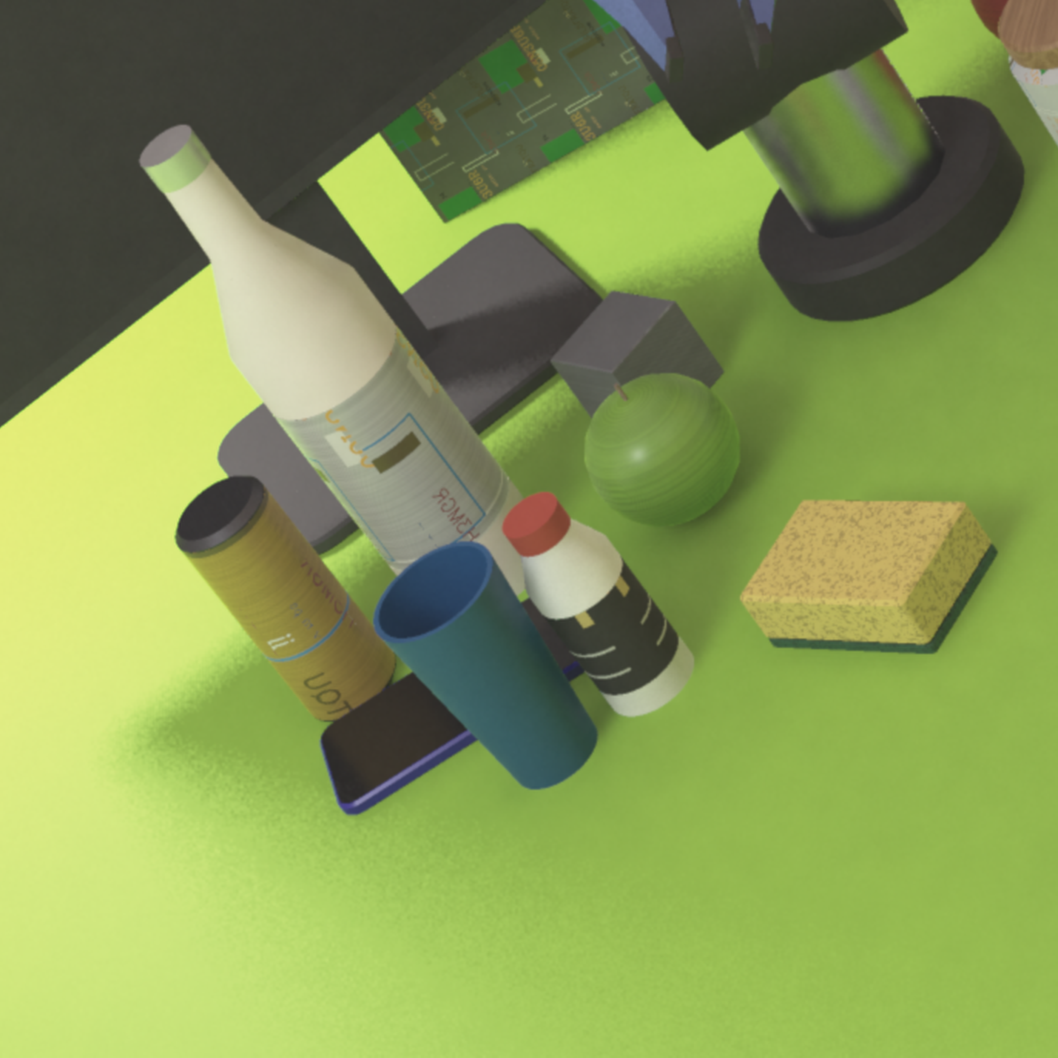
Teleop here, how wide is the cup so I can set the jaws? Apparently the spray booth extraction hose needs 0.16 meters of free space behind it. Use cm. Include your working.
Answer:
Depth: about 211.0 cm
Edge pixels: (449, 710), (535, 628)
Size in the image = sqrt((535 - 449)^2 + (710 - 628)^2) = 119 px
Focal length: about 4480 px
Physical size = depth * size in the image / focal length = 211.0 * 119 / 4480 = 5.6 cm
